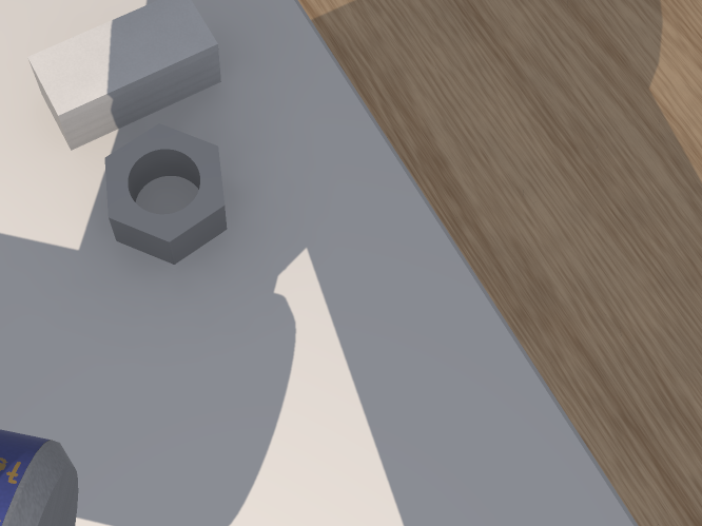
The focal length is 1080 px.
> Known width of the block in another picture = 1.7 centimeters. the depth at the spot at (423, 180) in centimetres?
123.8 centimetres
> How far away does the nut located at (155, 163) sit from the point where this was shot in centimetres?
36.7 centimetres
